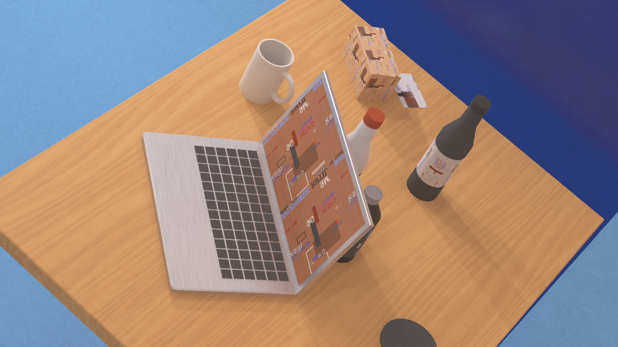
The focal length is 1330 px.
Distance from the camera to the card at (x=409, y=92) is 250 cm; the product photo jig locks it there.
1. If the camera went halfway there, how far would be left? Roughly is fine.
125 cm
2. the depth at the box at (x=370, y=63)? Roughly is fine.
240 cm
